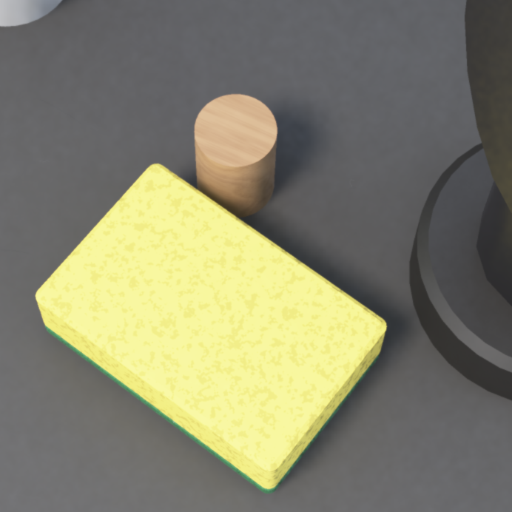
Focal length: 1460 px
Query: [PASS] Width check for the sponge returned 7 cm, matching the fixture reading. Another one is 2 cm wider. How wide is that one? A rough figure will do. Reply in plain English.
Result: It works out to 9 cm.
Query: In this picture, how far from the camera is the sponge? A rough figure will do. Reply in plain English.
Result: Relative to the camera, the sponge sits at a depth of 48 cm.
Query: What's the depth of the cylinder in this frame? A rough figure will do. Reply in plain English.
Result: The z-distance from the camera to the cylinder is 50 cm.
